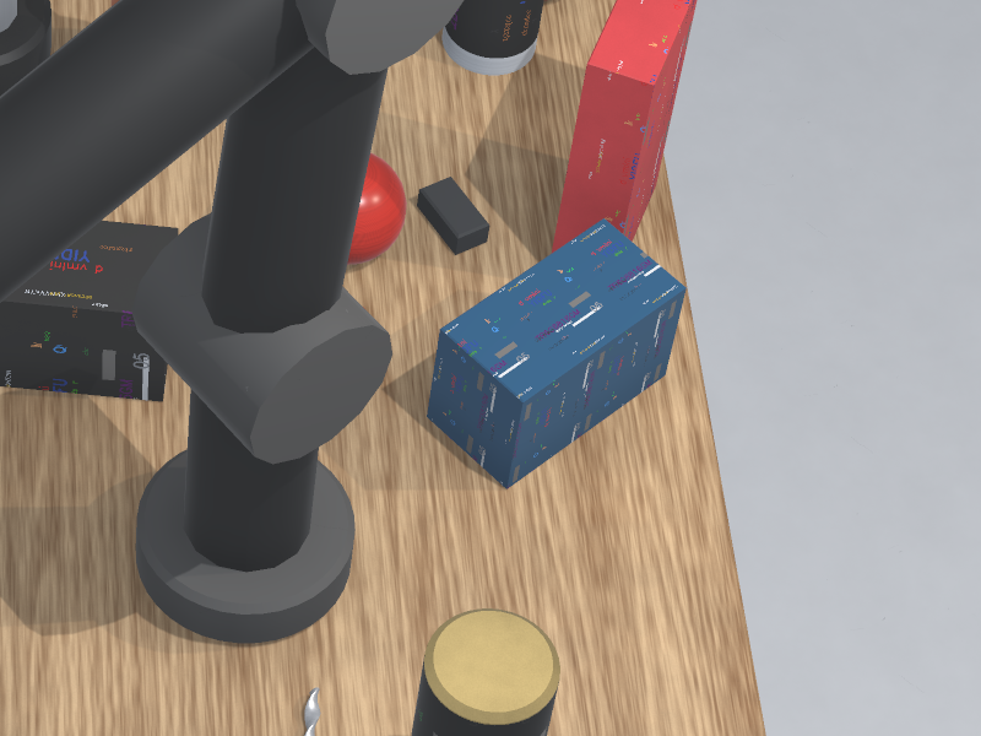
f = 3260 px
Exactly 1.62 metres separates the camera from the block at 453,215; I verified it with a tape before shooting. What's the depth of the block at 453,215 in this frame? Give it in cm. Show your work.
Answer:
Depth = 162.0 cm (your figure)
Answer: 162.0 cm
